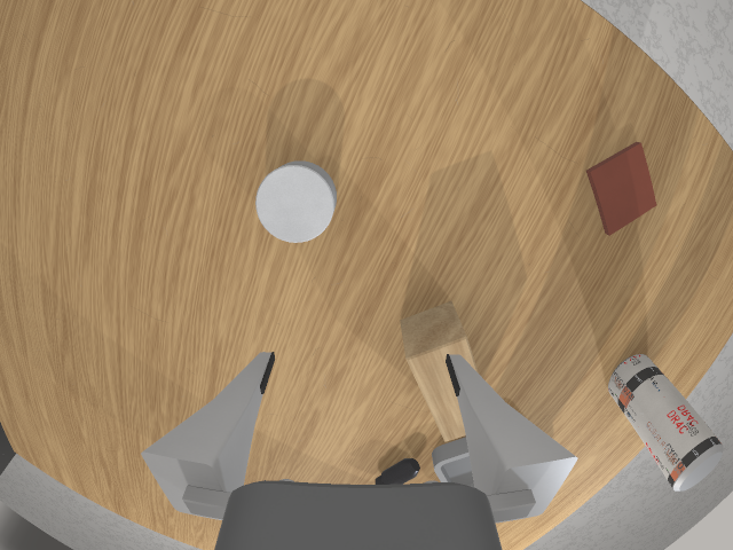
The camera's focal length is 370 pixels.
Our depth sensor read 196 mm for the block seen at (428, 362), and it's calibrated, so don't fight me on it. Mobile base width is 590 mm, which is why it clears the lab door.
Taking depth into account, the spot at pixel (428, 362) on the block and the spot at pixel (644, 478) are 2024 mm apart.
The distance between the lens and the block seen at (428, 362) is 196 mm.
